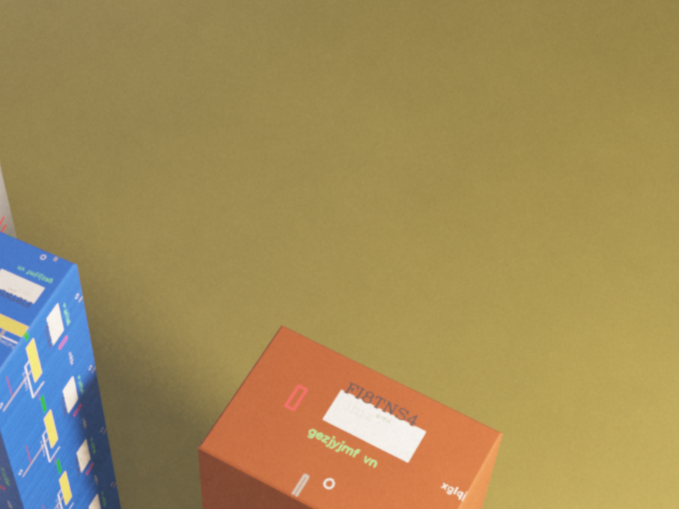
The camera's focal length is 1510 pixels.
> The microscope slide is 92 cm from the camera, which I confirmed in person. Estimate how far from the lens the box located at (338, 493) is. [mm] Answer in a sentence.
The camera is separated from the box located at (338, 493) by 533 millimeters.
